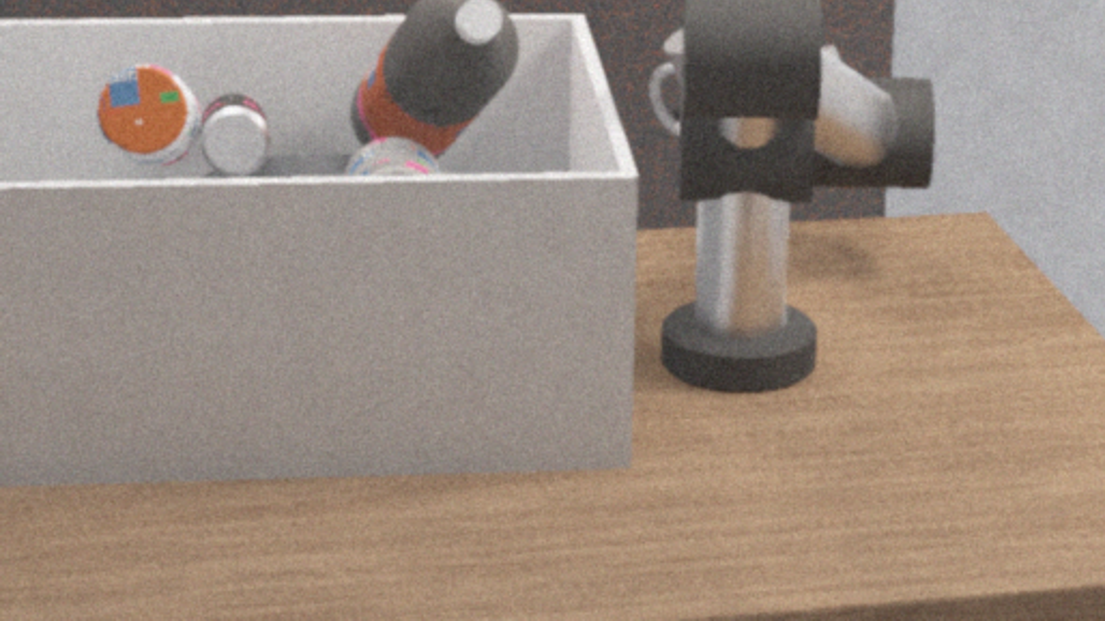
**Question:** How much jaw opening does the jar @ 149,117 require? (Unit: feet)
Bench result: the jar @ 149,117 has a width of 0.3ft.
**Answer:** 0.3ft

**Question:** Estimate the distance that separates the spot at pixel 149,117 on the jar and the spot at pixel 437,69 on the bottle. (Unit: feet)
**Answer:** 0.9ft

